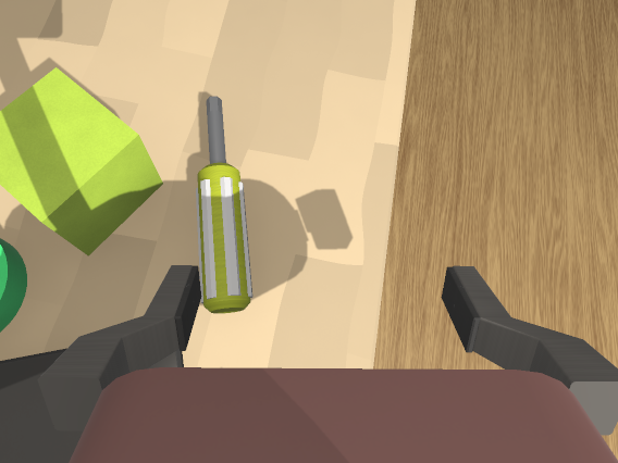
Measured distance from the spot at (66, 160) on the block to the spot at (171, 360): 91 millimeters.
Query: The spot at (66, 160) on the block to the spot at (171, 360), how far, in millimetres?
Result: 91 millimeters
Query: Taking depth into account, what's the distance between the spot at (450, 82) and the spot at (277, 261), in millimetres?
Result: about 1007 millimeters
